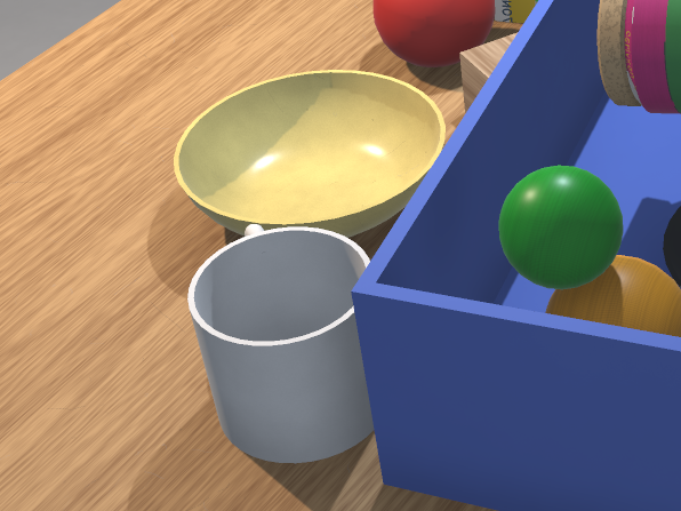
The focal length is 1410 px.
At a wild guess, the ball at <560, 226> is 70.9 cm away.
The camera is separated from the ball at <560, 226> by 61.3 cm.
